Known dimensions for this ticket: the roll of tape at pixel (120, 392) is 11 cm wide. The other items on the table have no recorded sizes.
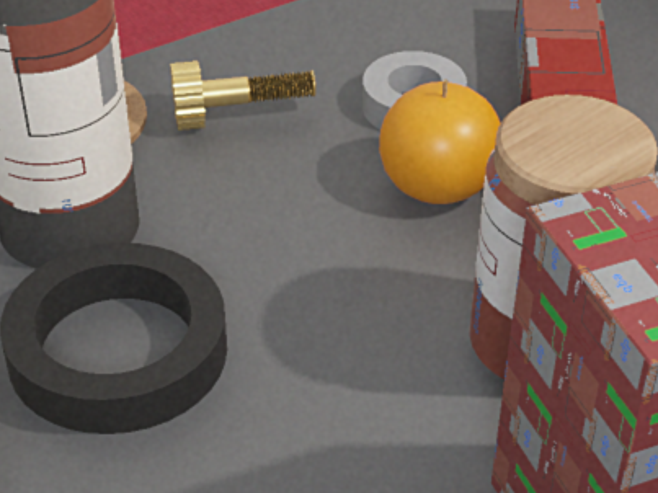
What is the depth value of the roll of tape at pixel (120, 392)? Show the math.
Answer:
Real size = 11.0 cm (given)
Opposite edges: (0, 338), (226, 338)
Size in pixels = 226 - 0 = 226 px
Focal length: about 1430 px
Distance = focal length * real size / size in pixels = 1430 * 11.0 / 226 = 69.6 cm
